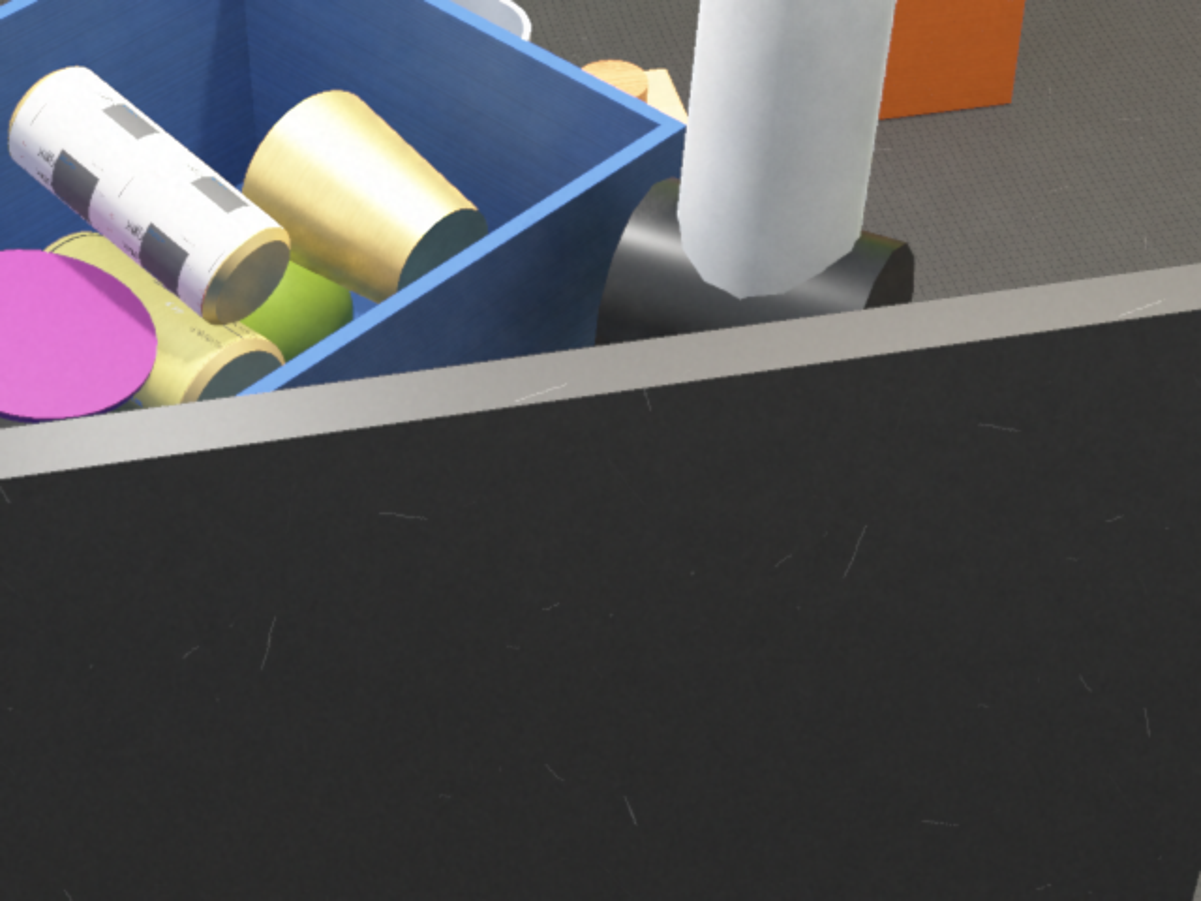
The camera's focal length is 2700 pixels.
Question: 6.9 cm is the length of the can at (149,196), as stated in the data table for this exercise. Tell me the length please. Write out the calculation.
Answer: Actual size: about 6.9 cm (as stated)
Answer: 6.9 cm
